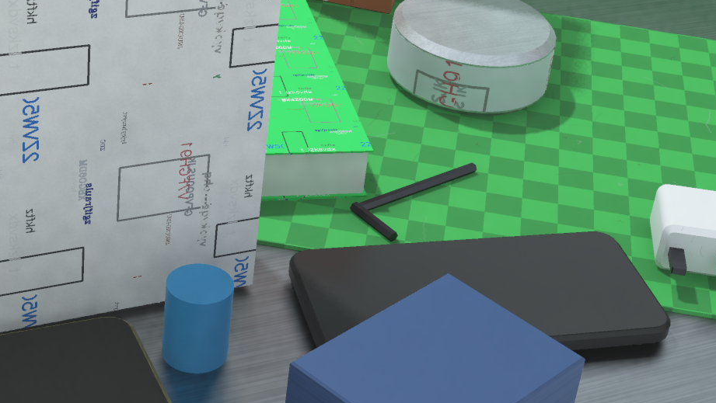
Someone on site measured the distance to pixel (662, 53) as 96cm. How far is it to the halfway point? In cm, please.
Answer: 48cm
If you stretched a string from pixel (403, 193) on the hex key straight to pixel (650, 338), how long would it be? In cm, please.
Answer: 15cm
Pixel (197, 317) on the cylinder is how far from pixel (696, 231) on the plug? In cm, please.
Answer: 25.3cm
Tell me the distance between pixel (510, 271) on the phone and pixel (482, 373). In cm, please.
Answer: 15.5cm
